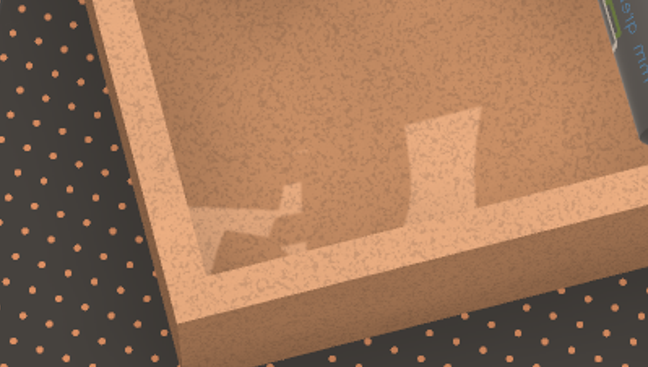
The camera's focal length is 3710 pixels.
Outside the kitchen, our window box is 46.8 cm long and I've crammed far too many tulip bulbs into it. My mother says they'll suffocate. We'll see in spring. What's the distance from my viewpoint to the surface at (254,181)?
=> 125 cm
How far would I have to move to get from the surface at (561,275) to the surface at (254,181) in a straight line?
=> 10.9 cm
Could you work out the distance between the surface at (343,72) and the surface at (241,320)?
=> 12.3 cm
